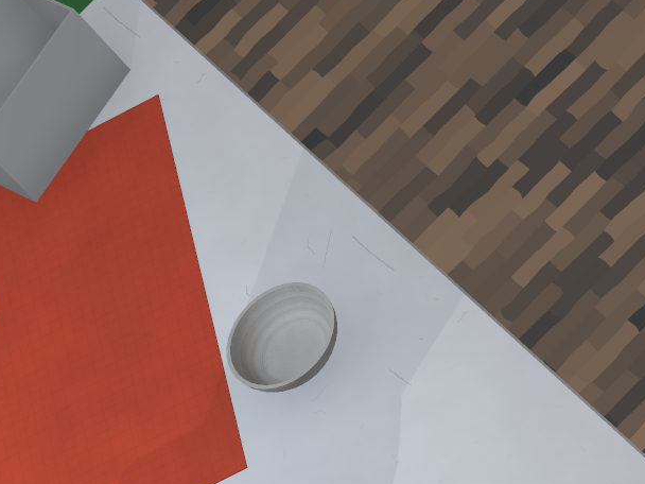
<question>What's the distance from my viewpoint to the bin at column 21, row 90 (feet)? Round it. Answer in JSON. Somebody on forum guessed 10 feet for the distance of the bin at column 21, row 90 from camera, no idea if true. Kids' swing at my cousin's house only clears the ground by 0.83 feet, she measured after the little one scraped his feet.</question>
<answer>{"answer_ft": 13}</answer>
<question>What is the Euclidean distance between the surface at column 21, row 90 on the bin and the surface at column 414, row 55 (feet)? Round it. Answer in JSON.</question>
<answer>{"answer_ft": 3}</answer>
